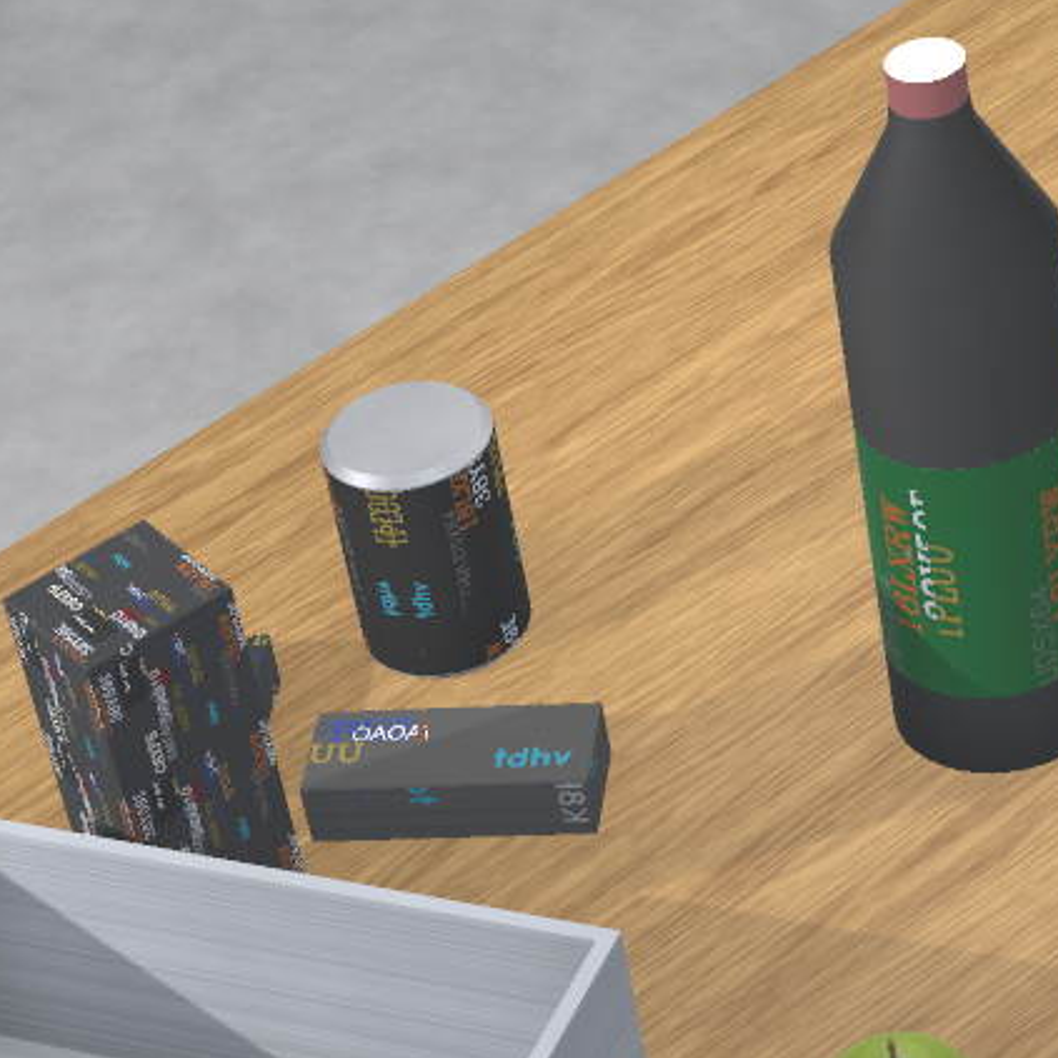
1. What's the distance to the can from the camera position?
1.86 metres, roughly.
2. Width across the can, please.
Probably around 0.07 metres.
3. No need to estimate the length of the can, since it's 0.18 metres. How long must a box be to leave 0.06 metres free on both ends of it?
That comes to 0.3 metres.
